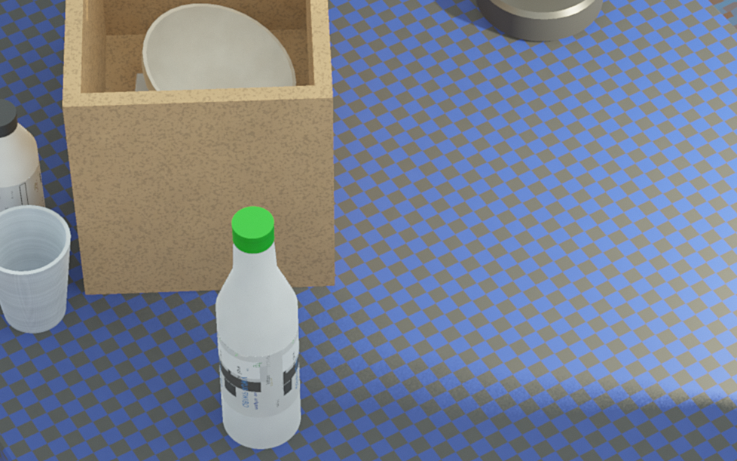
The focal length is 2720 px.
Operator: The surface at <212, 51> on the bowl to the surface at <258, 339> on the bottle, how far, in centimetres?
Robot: Roughly 41 centimeters.
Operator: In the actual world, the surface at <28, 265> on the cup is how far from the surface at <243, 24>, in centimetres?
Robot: Roughly 30 centimeters.
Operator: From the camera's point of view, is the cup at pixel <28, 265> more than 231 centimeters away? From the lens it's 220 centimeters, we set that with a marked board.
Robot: No.
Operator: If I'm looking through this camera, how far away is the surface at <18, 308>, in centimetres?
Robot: Roughly 216 centimeters.
